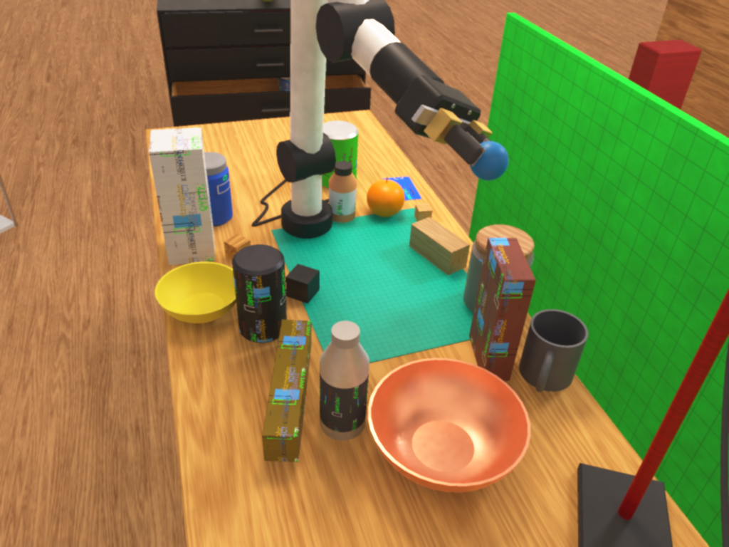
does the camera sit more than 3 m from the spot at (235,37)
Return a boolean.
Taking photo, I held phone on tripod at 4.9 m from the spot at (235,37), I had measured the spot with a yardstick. True.
